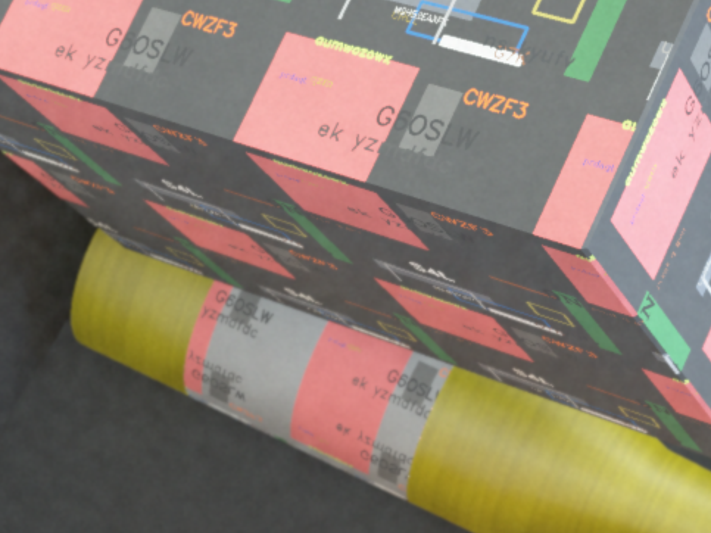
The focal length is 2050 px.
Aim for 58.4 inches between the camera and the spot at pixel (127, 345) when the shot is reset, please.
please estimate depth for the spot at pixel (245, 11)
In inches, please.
Roughly 17.2 inches.
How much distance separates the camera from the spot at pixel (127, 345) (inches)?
Roughly 24.3 inches.
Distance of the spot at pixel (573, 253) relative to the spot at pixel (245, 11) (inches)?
Roughly 3.8 inches.
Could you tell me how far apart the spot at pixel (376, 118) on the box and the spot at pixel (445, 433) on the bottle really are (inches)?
Roughly 7.3 inches.
